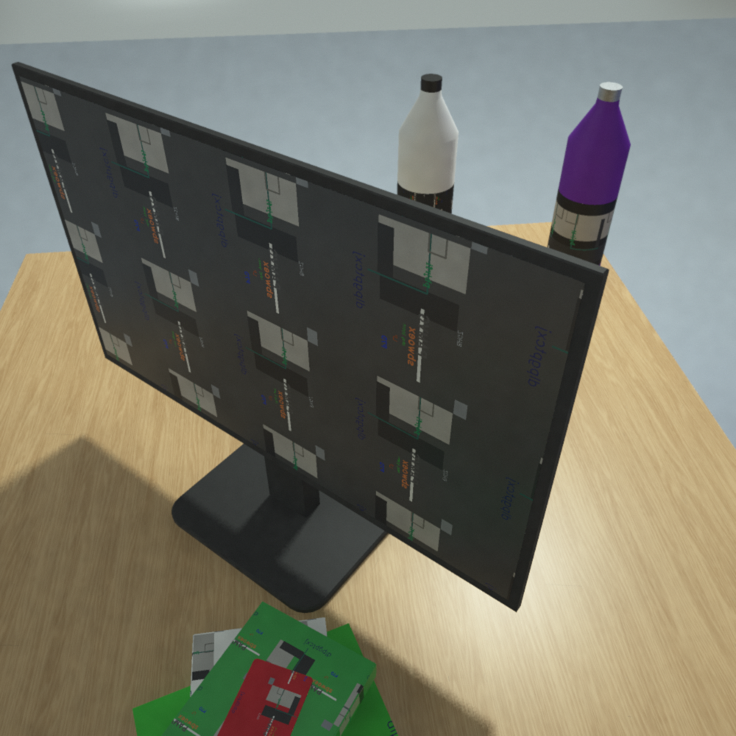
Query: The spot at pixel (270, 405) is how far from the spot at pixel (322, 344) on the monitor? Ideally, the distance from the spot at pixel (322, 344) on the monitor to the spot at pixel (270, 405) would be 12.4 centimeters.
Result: Approximately 13.3 centimeters
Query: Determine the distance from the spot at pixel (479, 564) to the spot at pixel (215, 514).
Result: Approximately 32.8 centimeters
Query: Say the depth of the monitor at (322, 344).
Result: Approximately 58.6 centimeters
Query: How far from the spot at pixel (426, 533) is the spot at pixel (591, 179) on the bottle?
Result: Approximately 62.4 centimeters
